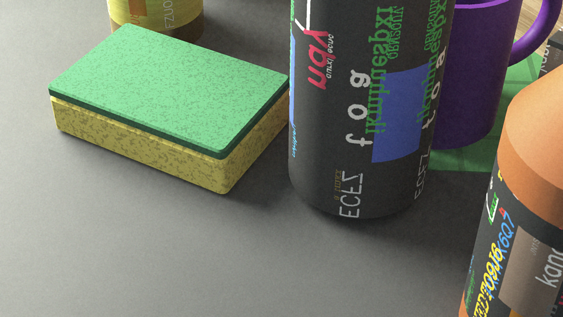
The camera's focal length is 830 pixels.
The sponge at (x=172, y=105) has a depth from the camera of 38.6 centimetres.
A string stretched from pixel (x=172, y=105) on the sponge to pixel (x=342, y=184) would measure 9.1 centimetres.
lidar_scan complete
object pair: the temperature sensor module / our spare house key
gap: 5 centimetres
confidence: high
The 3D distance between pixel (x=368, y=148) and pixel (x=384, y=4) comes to 6.7 centimetres.
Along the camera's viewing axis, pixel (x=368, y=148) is 33.6 centimetres out.
